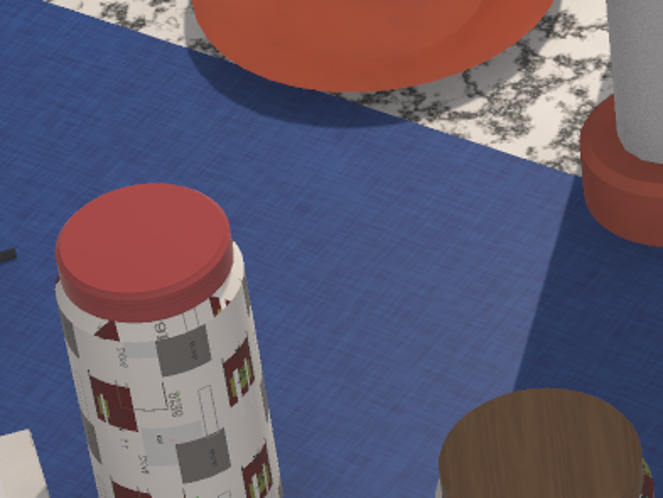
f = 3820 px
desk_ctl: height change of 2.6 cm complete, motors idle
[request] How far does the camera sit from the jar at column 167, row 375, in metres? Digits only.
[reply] 1.41
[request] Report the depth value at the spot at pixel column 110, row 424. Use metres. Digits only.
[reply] 1.43
